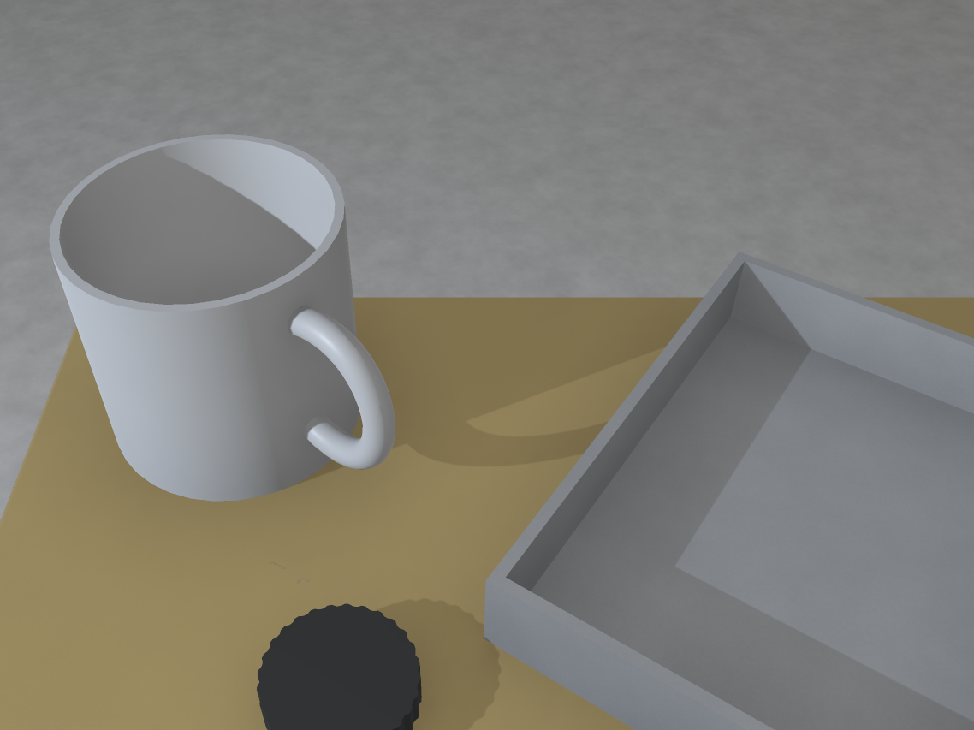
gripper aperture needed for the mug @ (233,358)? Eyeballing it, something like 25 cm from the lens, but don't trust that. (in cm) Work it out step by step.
Distance from the camera ≈ 32.2 cm
Edges: (85, 350), (351, 284)
Size in pixels = √((351 - 85)² + (350 - 284)²) = 274 px
Focal length ≈ 1030 px
True size = distance from the camera × size in pixels / focal length = 32.2 × 274 / 1030 = 8.6 cm
